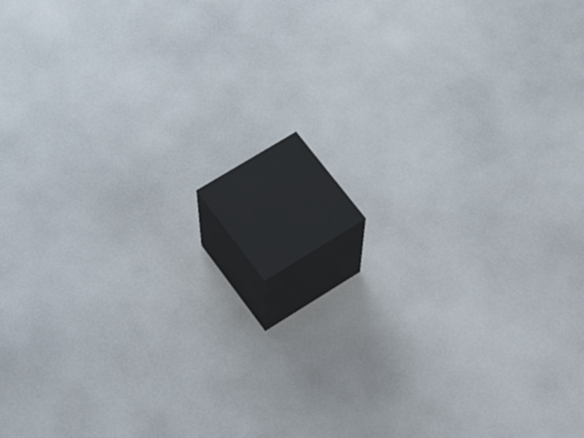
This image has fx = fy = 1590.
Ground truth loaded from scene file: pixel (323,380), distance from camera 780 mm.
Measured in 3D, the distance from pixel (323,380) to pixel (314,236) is 76 mm.
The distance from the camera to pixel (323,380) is 780 mm.
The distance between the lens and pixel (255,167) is 769 mm.
